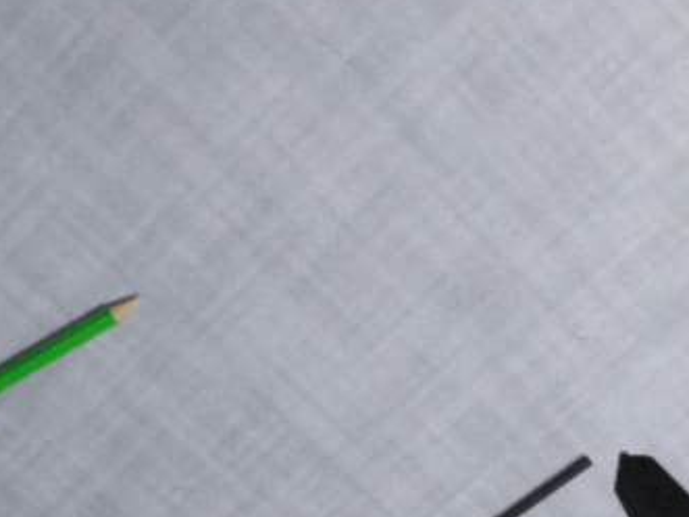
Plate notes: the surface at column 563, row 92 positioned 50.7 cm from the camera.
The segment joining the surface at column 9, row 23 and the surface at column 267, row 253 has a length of 15.2 cm.
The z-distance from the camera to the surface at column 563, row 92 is 50.7 cm.
